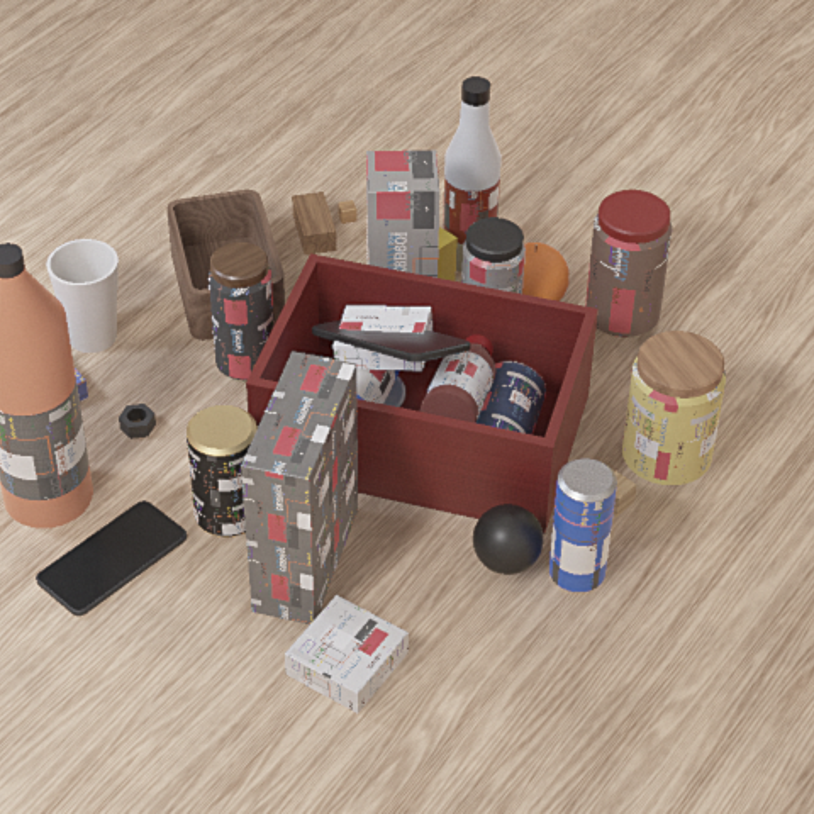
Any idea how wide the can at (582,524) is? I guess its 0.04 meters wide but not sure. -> For the can at (582,524), the width is 0.05 meters.
